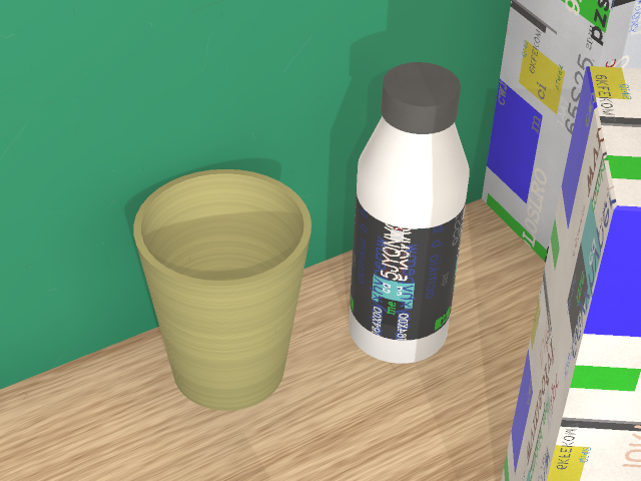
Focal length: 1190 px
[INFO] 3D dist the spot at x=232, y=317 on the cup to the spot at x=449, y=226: 9.6cm.
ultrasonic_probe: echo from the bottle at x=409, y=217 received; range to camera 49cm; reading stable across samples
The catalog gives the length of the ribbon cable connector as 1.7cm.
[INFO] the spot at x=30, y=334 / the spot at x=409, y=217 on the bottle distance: 17.4cm.
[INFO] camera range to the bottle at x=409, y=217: 49cm.
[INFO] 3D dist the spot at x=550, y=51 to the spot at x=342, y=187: 11.7cm.
